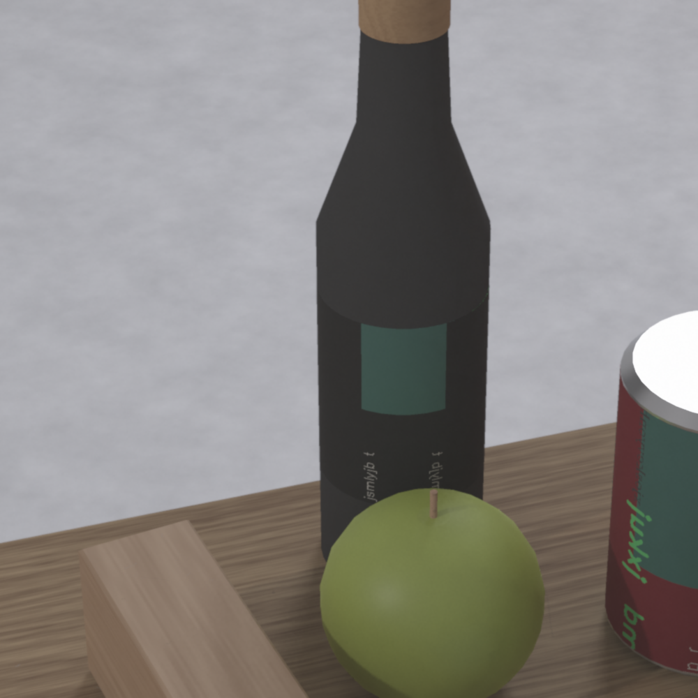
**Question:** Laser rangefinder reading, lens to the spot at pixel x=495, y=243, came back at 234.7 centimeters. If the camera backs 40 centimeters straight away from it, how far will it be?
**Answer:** It works out to 274.7 centimeters.

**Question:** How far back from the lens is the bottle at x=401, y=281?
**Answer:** The depth is 76.5 centimeters.

